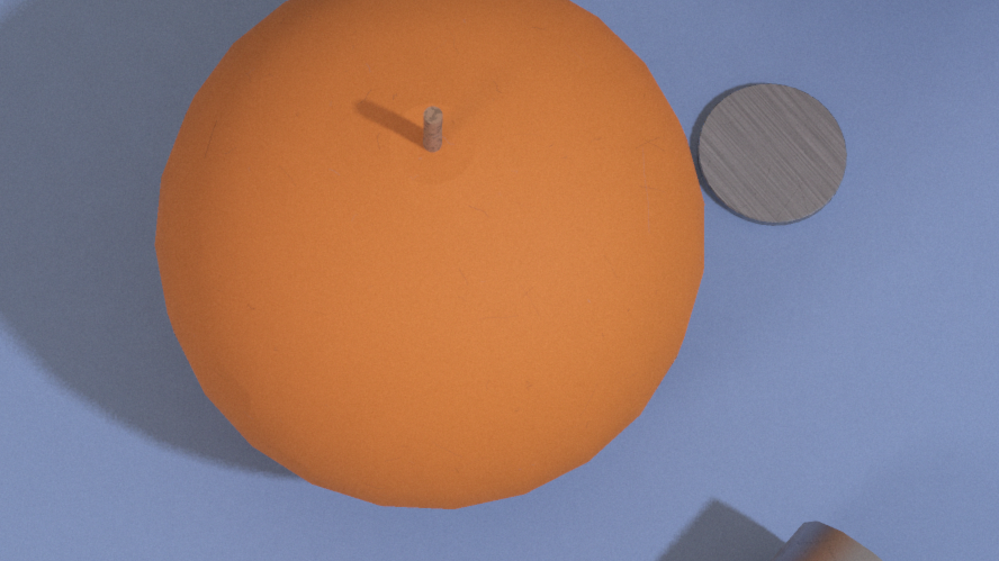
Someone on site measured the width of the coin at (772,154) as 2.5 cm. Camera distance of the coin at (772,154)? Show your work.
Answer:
Physical size = 2.5 cm (as stated)
Edge pixels: (704, 121), (837, 187)
Size in the image = sqrt((837 - 704)**2 + (187 - 121)**2) = 148 px
Focal length ~ 2340 px
Distance from the camera = focal length * physical size / size in the image = 2340 * 2.5 / 148 = 39.5 cm
